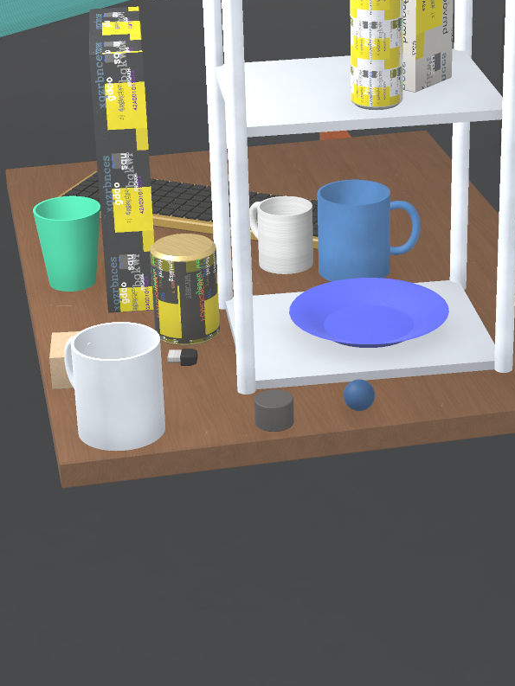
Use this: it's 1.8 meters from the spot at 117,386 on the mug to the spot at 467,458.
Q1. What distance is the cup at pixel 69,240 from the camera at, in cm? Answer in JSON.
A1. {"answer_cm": 226}

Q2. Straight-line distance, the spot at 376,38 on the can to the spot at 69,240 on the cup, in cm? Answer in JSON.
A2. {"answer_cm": 55}

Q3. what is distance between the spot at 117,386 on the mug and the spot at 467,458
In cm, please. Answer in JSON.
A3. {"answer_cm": 180}

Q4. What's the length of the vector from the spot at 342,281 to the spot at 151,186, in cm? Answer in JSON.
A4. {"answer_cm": 48}

